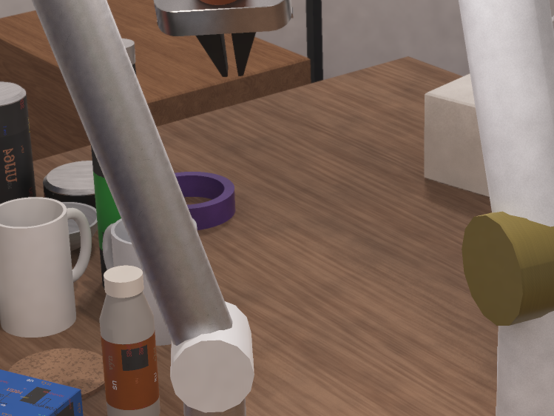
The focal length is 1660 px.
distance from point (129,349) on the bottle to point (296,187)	0.494 m
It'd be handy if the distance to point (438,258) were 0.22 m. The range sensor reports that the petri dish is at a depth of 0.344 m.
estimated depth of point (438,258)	1.568 m
